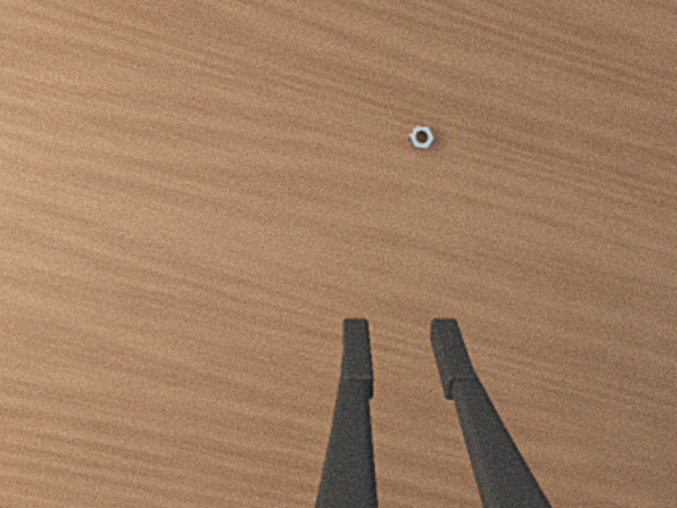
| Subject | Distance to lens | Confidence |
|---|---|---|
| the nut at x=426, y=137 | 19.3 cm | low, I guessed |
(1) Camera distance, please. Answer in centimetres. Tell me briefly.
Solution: The nut at x=426, y=137 sits 23.4 cm from the camera.
